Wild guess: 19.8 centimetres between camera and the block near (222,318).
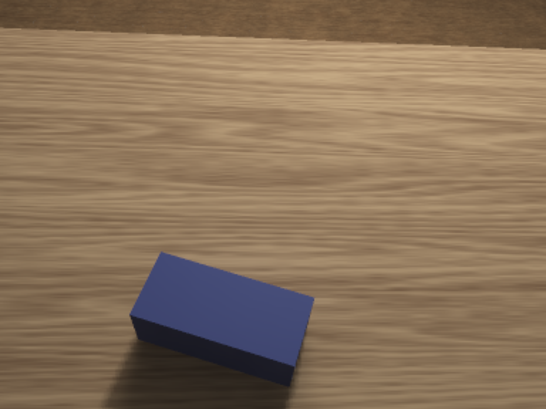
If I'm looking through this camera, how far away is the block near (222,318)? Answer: Approx. 26.1 centimetres
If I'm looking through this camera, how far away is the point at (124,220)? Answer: Approx. 32.3 centimetres
